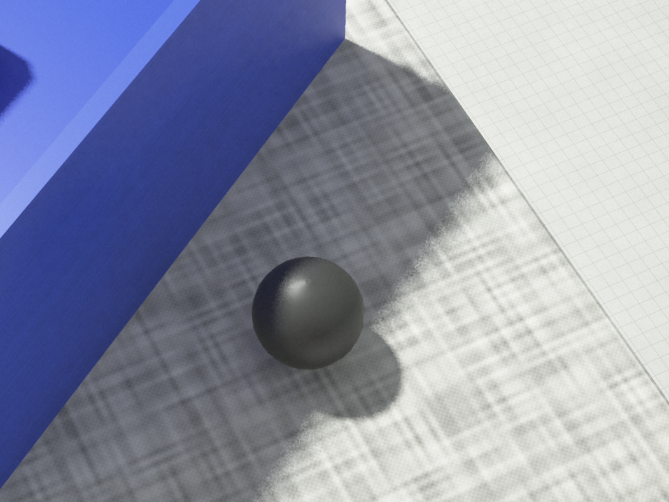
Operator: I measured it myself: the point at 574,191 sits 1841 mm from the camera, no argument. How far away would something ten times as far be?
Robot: 18410 mm
